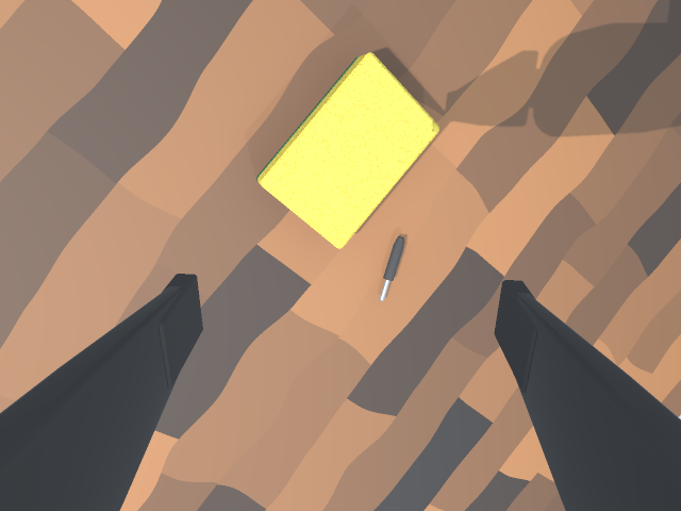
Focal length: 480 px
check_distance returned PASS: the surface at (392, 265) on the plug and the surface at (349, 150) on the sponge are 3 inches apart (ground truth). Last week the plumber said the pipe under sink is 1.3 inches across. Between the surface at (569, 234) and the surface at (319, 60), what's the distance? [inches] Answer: Straight line: 8 inches.
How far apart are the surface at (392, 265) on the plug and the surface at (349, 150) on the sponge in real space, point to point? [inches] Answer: 3 inches, going by the figure you gave.
